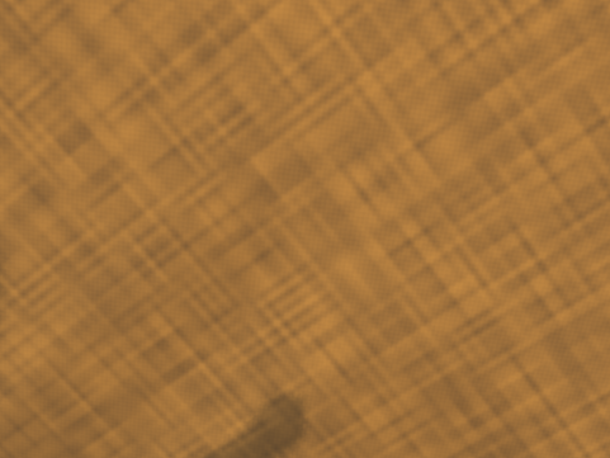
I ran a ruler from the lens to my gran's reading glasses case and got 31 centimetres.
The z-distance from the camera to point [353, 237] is 21.9 centimetres.
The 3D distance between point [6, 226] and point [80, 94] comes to 5.5 centimetres.
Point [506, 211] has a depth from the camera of 21.8 centimetres.
